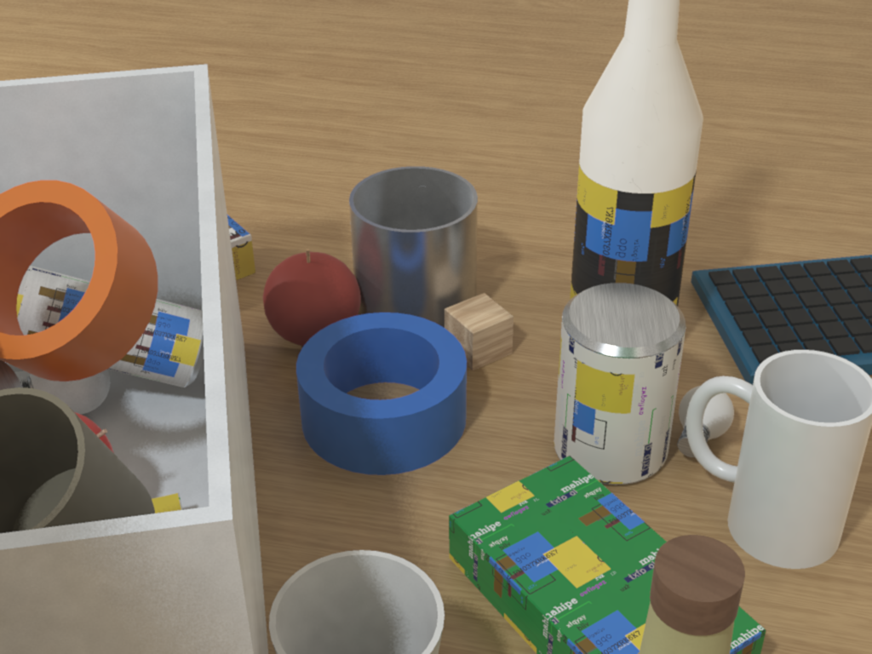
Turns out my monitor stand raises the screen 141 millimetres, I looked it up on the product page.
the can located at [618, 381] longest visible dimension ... 125 millimetres
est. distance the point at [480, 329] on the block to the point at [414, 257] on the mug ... 68 millimetres
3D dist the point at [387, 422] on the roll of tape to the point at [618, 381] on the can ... 146 millimetres
